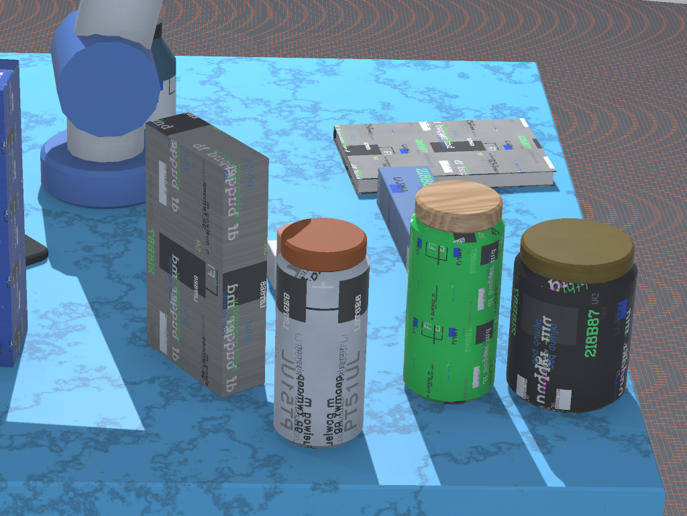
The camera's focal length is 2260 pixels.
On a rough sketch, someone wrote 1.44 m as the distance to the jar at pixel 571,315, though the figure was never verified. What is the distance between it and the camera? Roughly 1.6 m.
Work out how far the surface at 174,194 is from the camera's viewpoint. Roughly 1.63 m from the viewpoint.
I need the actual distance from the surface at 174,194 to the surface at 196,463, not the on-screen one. Close to 0.2 m.
